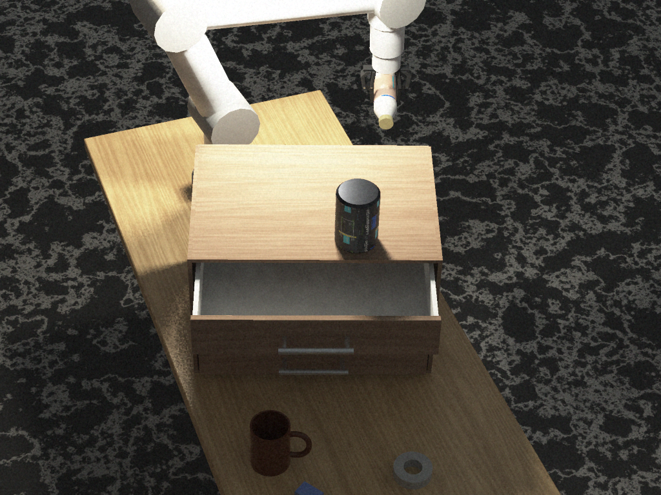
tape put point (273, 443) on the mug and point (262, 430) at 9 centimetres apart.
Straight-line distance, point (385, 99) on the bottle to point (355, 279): 72 centimetres.
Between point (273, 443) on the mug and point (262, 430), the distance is 9 centimetres.
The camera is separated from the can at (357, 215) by 290 centimetres.
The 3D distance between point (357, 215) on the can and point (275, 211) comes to 23 centimetres.
